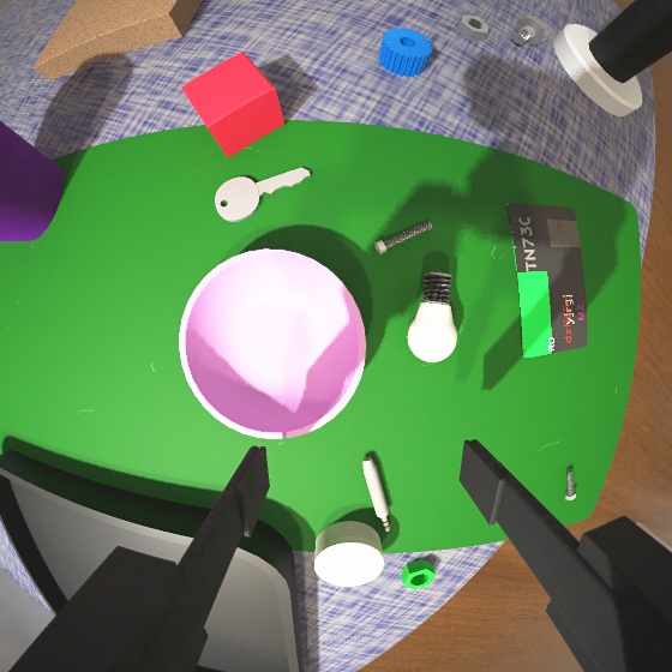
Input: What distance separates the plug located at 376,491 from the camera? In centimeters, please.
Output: 15.2 cm
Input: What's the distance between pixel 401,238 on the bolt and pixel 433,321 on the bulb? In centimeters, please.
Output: 4.3 cm
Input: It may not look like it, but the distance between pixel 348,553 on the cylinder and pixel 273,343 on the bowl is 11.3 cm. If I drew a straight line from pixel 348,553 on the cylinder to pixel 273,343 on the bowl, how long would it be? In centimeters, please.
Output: 11.3 cm
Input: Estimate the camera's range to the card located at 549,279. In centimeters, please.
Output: 14.2 cm
